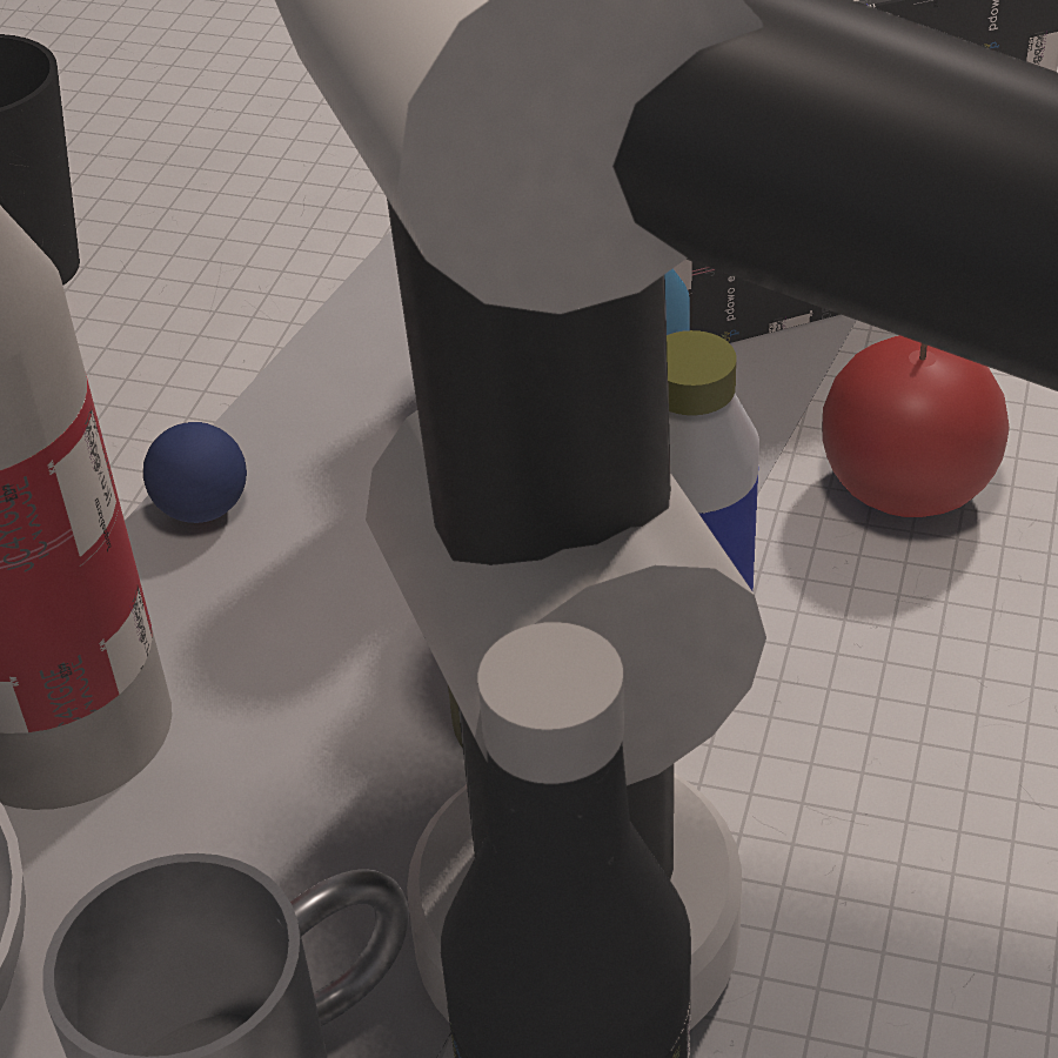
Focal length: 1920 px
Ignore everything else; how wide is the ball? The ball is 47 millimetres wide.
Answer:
47 millimetres
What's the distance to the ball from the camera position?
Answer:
Approx. 901 millimetres
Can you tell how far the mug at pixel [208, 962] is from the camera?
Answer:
Approx. 704 millimetres
